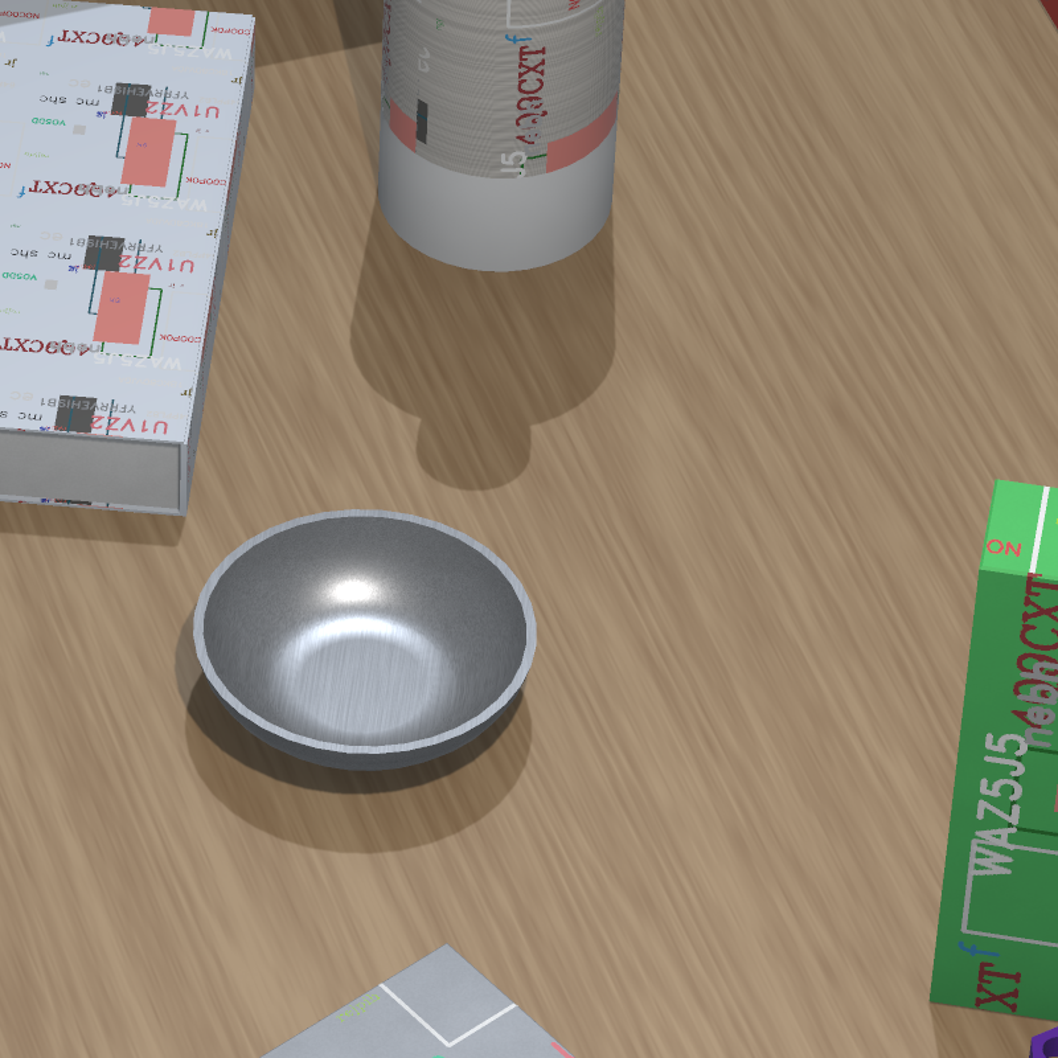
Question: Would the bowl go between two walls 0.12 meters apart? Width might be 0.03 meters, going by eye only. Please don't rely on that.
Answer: Yes.

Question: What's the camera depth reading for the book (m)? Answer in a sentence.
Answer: The book sits 2.3 meters from the camera.

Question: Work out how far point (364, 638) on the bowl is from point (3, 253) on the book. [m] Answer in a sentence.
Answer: Taking depth into account, point (364, 638) on the bowl and point (3, 253) on the book are 0.18 meters apart.

